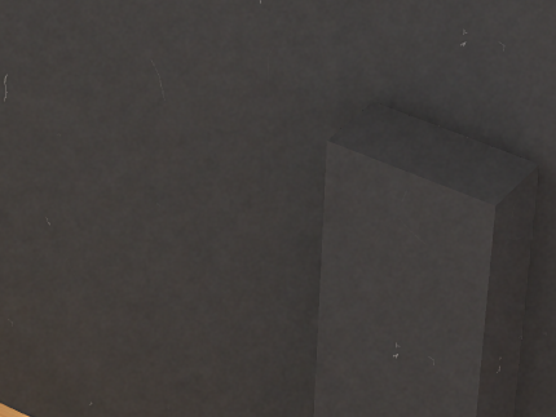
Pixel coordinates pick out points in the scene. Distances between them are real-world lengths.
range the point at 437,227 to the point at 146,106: 124 millimetres
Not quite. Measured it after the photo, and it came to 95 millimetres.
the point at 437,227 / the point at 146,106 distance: 95 millimetres
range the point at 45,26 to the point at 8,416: 221 millimetres
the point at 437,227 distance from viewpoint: 591 millimetres
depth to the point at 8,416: 851 millimetres
